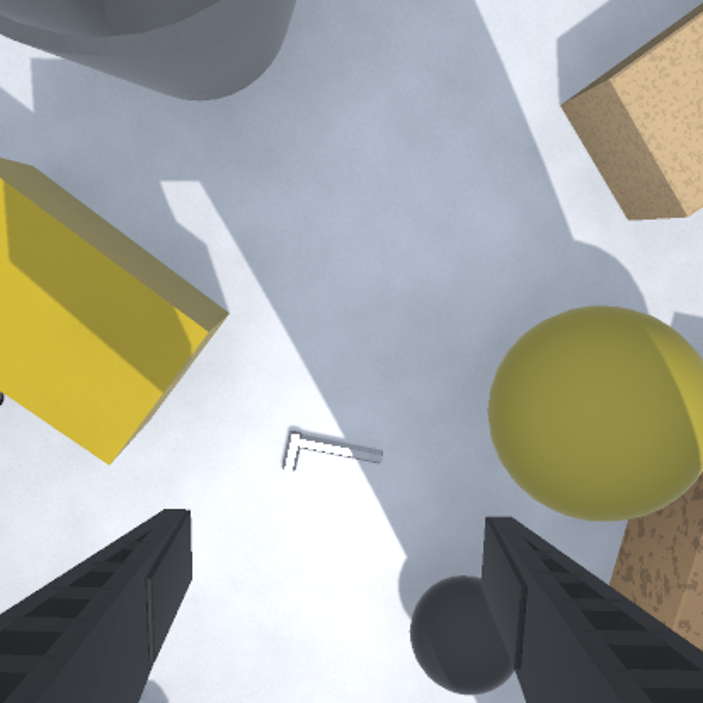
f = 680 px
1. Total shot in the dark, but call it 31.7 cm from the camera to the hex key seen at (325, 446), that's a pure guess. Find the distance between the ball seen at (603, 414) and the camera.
Approx. 18.1 cm.
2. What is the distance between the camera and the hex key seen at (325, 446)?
Approx. 24 cm.
